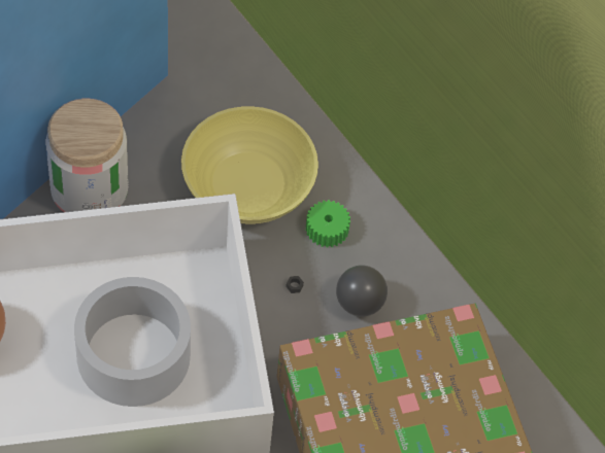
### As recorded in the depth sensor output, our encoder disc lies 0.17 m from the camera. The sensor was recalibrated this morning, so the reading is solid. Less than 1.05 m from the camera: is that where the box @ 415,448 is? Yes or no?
No.

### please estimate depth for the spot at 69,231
1.51 m.

